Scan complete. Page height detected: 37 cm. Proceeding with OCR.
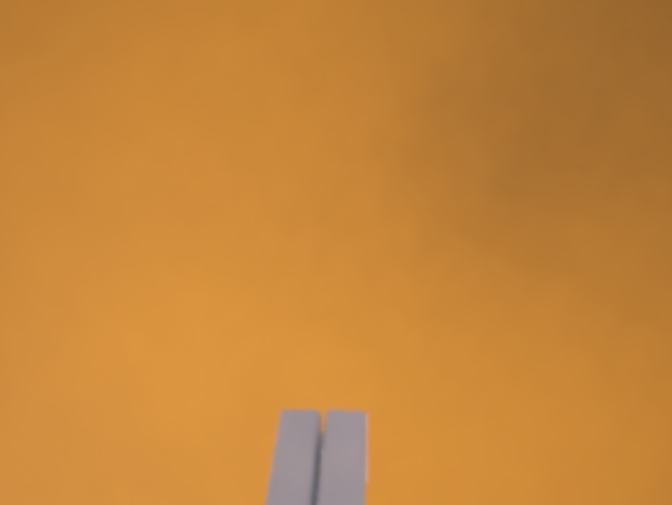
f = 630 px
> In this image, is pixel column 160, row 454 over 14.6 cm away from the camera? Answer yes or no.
yes
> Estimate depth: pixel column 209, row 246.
It's 16.9 cm away.
